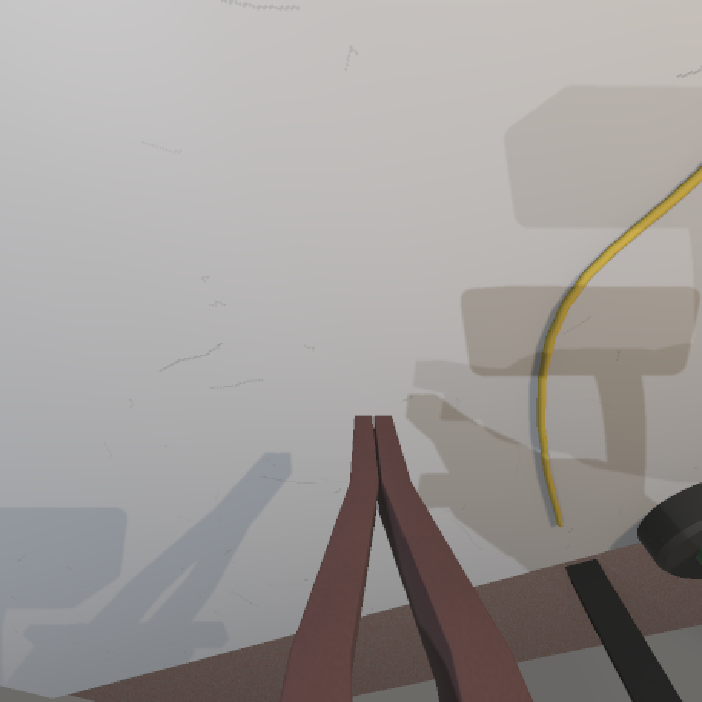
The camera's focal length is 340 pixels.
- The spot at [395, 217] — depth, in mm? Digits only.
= 115
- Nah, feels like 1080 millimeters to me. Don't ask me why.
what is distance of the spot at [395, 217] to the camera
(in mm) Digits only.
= 115
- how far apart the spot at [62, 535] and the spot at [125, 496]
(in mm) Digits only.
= 63
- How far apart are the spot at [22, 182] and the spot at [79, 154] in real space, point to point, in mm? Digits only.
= 22
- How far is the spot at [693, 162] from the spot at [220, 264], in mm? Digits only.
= 160
